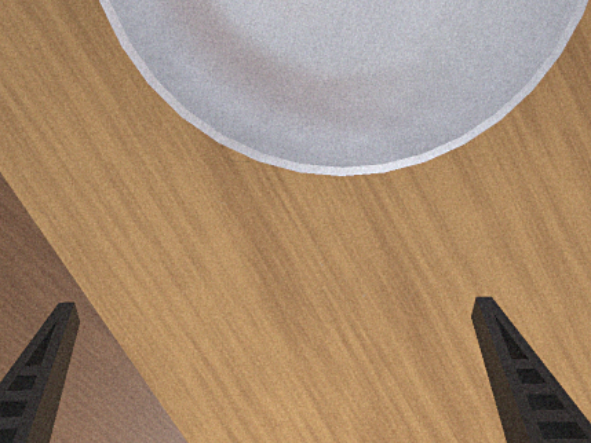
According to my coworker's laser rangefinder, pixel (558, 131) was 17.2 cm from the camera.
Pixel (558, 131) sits 17.2 cm from the camera.
